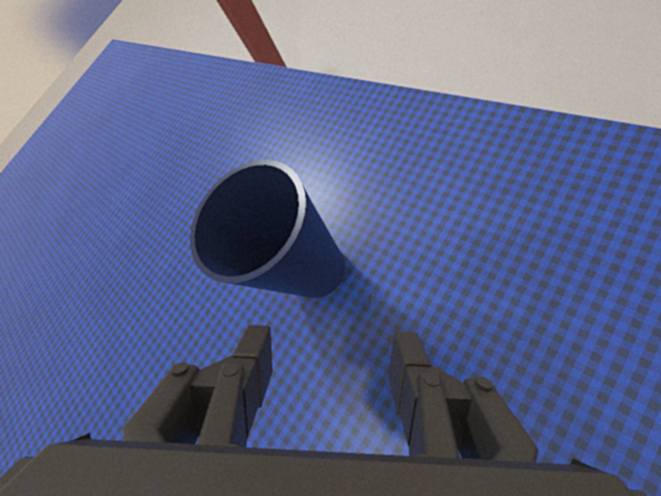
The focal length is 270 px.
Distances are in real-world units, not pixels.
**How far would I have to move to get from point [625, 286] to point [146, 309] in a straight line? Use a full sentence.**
Going straight from point [625, 286] to point [146, 309] covers 37 cm.

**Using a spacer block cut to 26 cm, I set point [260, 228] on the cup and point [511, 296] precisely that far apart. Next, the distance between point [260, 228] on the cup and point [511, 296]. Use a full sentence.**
Going straight from point [260, 228] on the cup to point [511, 296] covers 26 cm.

